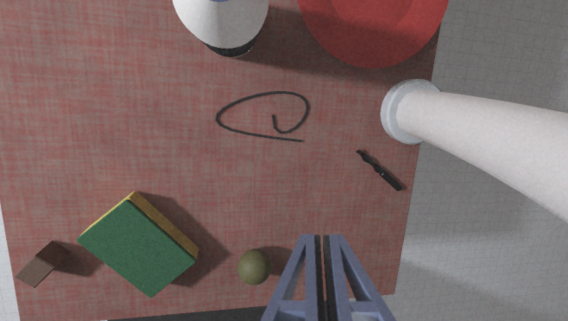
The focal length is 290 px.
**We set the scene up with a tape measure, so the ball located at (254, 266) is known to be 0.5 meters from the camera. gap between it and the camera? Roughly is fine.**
0.5 meters.

